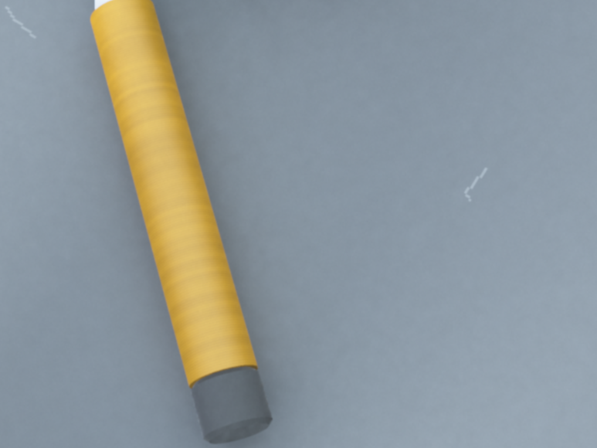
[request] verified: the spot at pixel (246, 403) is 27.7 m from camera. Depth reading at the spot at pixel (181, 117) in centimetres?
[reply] 29.9 centimetres
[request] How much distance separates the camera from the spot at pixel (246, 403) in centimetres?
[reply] It looks closer to 27.7 centimetres, so I'd double-check that 27.7 m.
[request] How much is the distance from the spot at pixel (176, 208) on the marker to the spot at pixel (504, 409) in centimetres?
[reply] 7.8 centimetres
